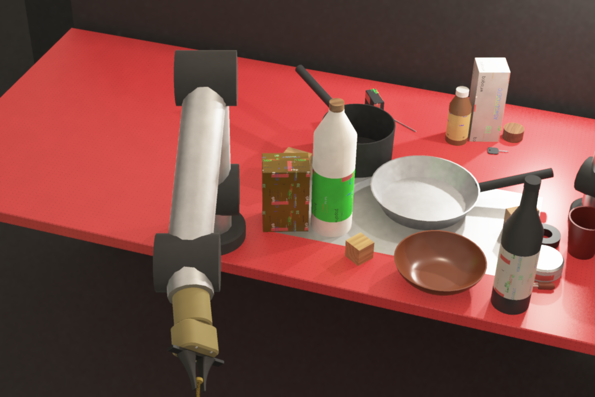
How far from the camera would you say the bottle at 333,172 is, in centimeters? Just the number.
213
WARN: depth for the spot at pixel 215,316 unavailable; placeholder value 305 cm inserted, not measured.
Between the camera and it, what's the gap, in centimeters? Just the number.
318
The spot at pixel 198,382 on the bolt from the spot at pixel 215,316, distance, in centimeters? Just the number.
142
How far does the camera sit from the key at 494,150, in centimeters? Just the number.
249
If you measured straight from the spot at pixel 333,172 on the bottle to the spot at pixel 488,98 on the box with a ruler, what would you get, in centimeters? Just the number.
53
